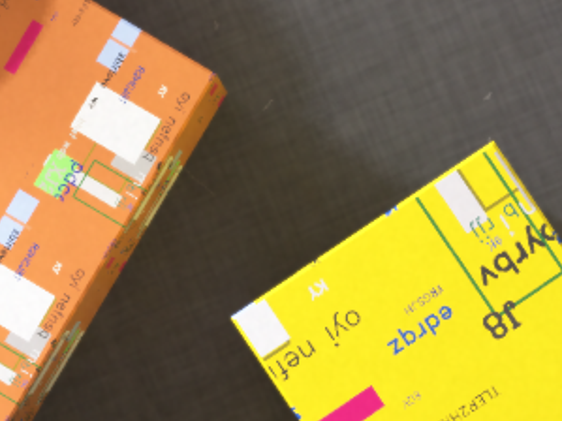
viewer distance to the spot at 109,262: 100.6 centimeters
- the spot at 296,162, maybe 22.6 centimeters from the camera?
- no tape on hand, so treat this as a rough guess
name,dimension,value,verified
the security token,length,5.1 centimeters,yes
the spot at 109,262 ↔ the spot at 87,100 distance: 4.4 centimeters
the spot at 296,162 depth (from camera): 106.3 centimeters
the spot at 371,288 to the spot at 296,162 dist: 18.8 centimeters
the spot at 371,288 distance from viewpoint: 87.8 centimeters
